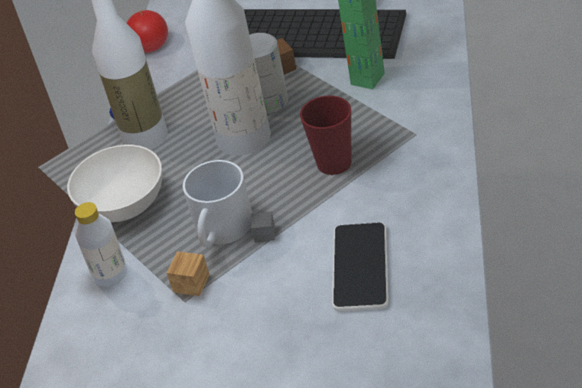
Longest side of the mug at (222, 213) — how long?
12 cm

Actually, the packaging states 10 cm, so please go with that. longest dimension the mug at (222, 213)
10 cm

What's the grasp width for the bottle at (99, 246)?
4 cm

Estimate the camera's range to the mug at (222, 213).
120 cm

